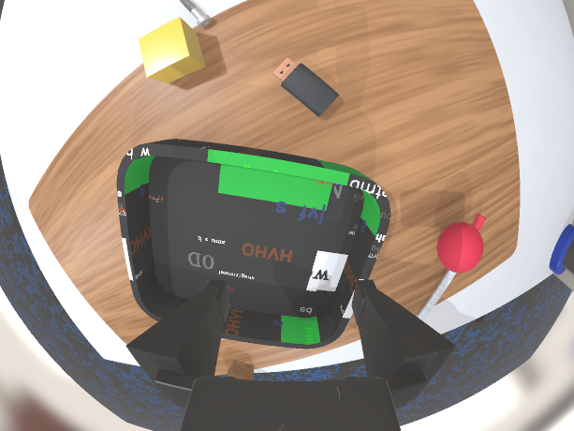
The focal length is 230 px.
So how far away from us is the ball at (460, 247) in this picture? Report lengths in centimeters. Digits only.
14.2

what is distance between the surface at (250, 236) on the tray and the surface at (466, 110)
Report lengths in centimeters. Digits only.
20.2

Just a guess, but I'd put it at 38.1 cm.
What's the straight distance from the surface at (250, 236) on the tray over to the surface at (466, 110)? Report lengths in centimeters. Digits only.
20.2

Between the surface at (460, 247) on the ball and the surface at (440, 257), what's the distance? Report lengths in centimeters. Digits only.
2.2

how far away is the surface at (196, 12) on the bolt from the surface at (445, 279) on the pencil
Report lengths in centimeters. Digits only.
30.5

